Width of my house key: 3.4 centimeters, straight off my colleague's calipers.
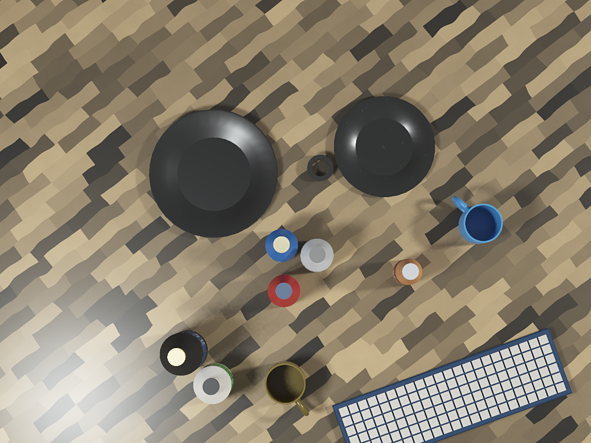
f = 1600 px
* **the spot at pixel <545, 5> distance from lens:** 306 centimeters
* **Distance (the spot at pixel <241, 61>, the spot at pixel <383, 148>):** 32 centimeters
